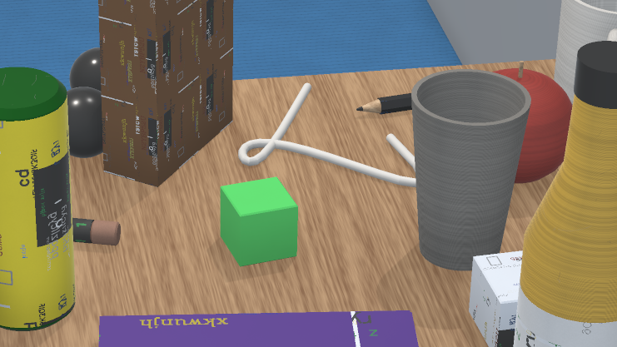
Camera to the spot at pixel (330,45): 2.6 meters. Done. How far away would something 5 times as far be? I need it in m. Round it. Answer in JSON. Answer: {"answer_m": 13}
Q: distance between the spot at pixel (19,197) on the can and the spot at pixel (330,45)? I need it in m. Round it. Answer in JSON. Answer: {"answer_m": 1.71}
